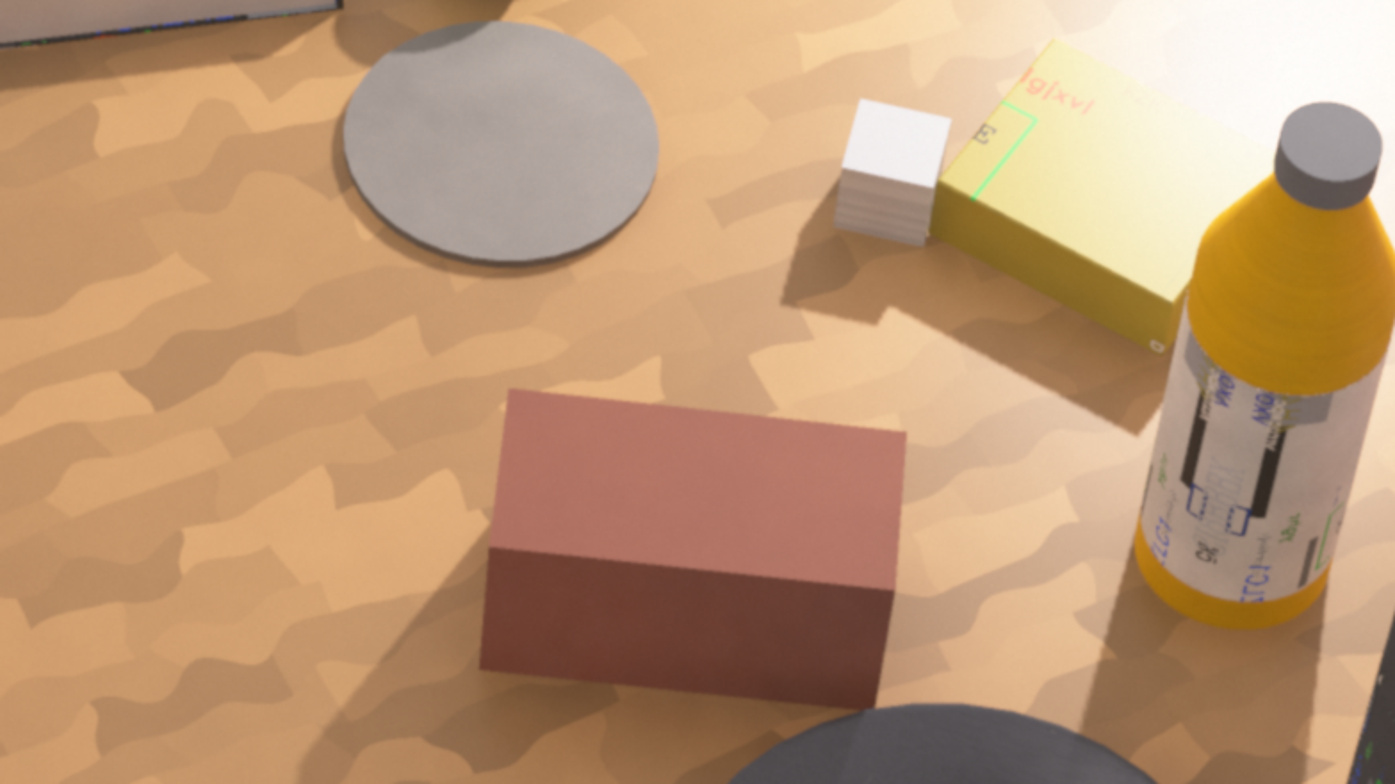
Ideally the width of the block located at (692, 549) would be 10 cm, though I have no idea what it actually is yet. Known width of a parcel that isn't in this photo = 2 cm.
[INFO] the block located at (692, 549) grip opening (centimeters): 12
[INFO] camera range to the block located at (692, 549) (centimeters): 180
